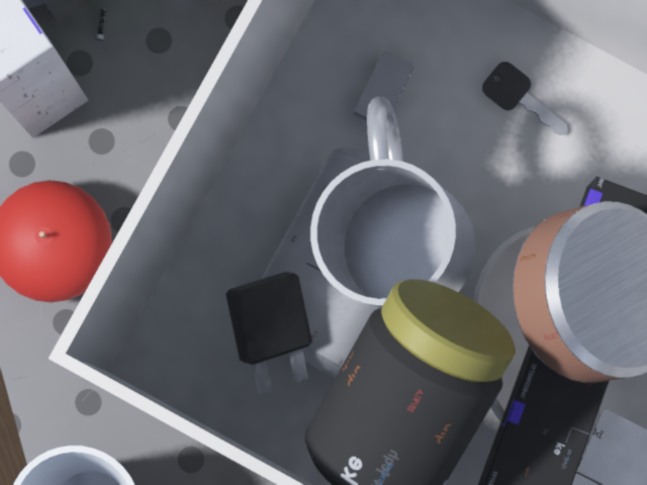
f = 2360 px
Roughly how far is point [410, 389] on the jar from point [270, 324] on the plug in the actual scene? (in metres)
0.137

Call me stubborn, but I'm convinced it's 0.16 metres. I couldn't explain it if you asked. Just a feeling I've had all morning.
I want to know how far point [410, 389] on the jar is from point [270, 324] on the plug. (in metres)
0.137

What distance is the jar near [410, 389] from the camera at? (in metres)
1.087

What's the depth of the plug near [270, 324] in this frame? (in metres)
1.203

